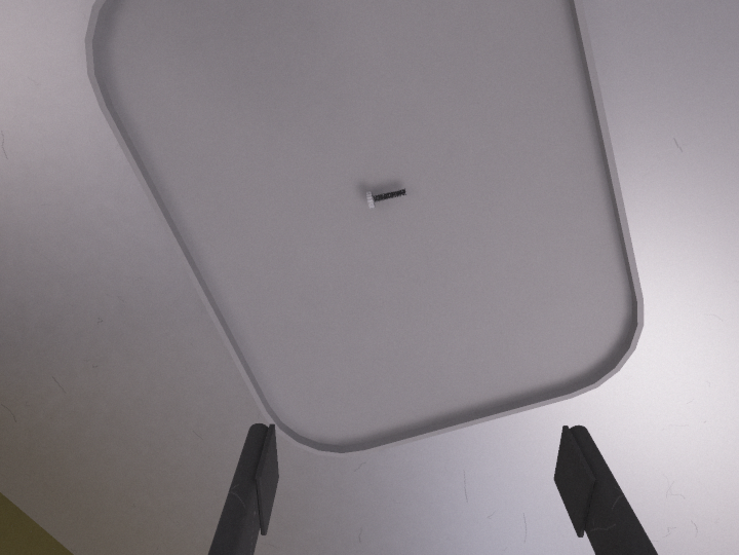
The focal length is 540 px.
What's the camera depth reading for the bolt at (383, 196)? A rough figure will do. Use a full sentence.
The distance from the camera to the bolt at (383, 196) is 0.29 m.
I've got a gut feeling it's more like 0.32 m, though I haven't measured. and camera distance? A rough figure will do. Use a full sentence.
Along the camera's viewing axis, the bolt at (383, 196) is 0.29 m out.
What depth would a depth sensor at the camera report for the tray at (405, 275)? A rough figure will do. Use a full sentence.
The distance from the camera to the tray at (405, 275) is 0.31 m.
